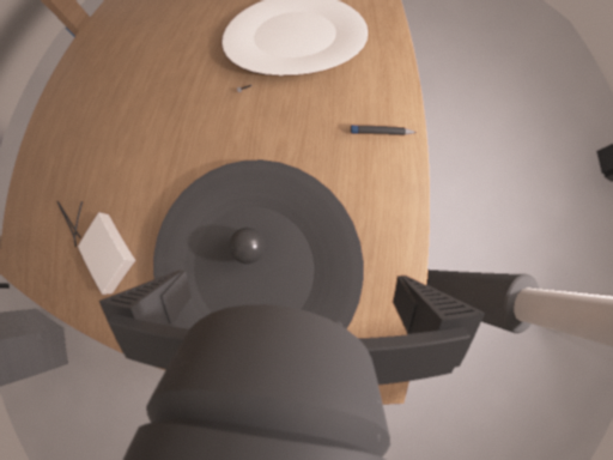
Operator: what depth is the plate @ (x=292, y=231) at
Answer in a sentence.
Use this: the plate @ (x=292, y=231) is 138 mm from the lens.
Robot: It's 138 mm, as stated.
